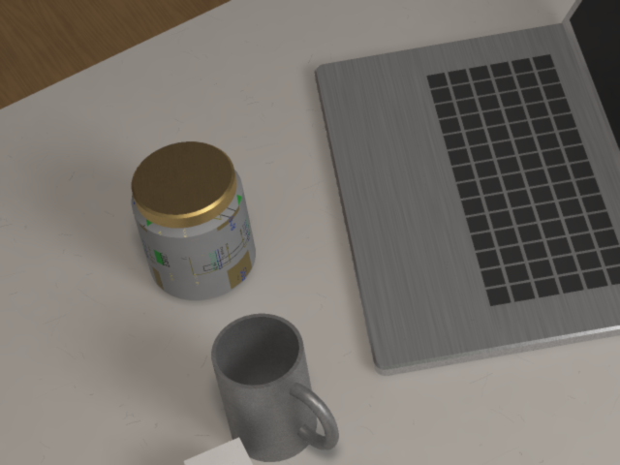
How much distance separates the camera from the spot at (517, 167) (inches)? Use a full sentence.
The depth of the spot at (517, 167) is 49.3 inches.
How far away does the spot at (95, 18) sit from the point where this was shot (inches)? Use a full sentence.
The z-distance from the camera to the spot at (95, 18) is 94 inches.
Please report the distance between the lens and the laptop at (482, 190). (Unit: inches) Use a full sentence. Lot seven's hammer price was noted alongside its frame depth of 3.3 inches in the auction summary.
The range from the camera to the laptop at (482, 190) is 48.8 inches.
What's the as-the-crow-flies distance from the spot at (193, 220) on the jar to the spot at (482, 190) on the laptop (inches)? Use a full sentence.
Measured point to point, the spot at (193, 220) on the jar and the spot at (482, 190) on the laptop are 9.9 inches apart.
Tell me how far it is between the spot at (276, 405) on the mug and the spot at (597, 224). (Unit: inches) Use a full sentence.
A string stretched from the spot at (276, 405) on the mug to the spot at (597, 224) would measure 12.6 inches.
